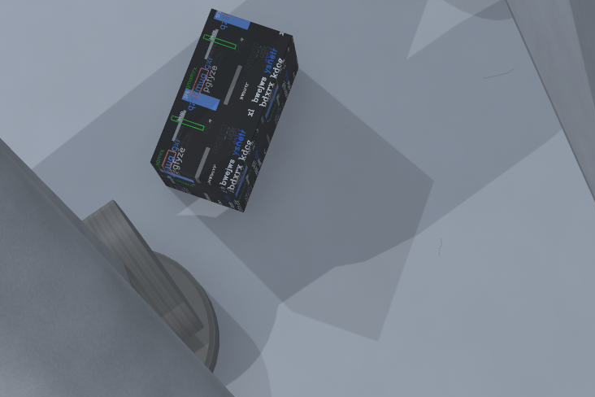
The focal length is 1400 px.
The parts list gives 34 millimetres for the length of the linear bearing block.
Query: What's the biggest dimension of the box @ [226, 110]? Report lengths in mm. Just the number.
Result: 140
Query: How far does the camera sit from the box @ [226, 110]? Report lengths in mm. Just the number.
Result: 1039
